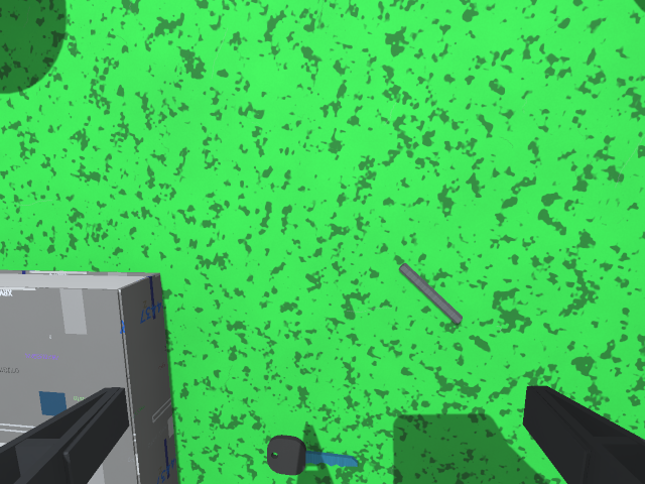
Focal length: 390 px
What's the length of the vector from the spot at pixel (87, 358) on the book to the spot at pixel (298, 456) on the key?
approximately 119mm
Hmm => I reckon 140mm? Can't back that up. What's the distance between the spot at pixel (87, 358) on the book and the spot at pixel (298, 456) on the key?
approximately 119mm
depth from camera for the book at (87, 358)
approximately 186mm
